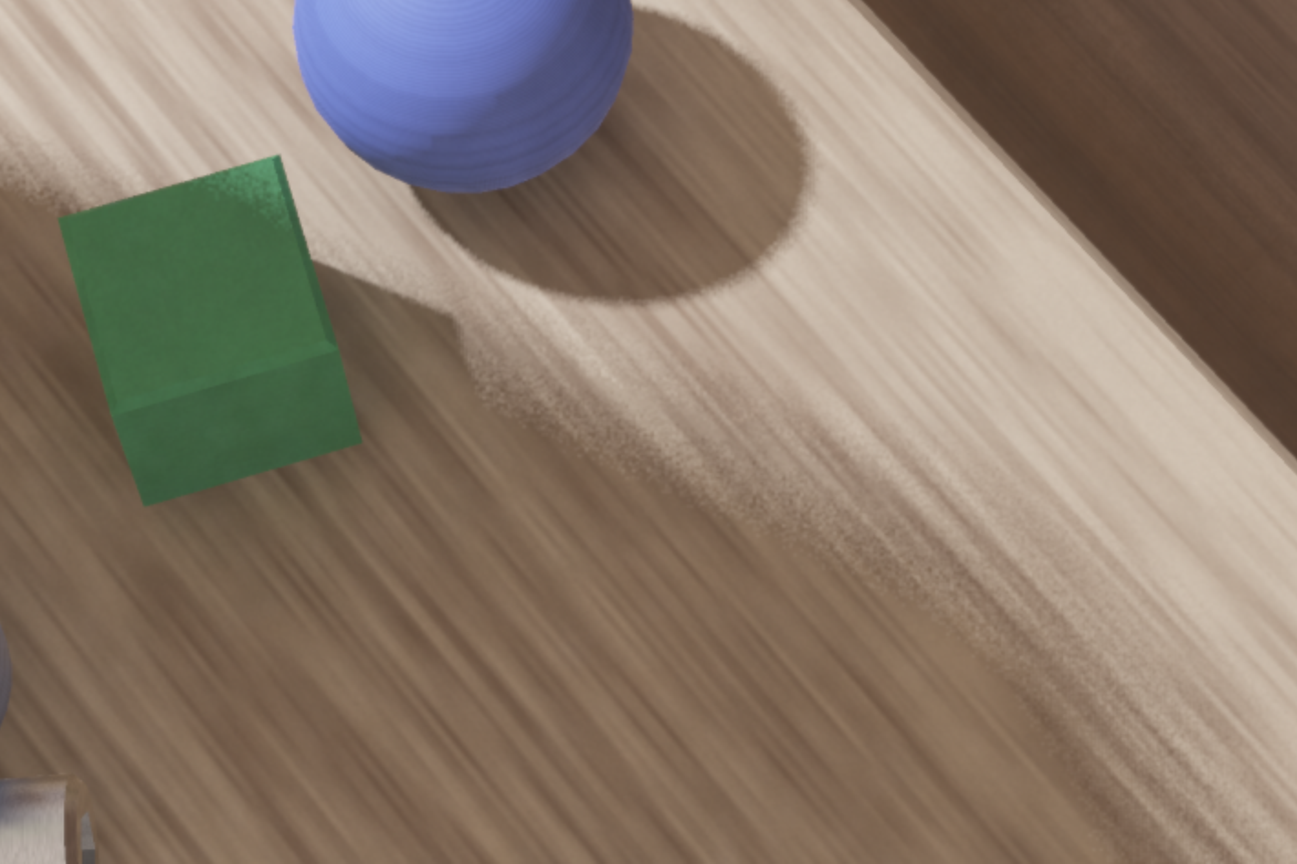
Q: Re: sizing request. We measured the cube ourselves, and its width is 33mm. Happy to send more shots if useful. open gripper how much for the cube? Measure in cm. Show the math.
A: Actual size = 3.3 cm (your figure)
Answer: 3.3 cm
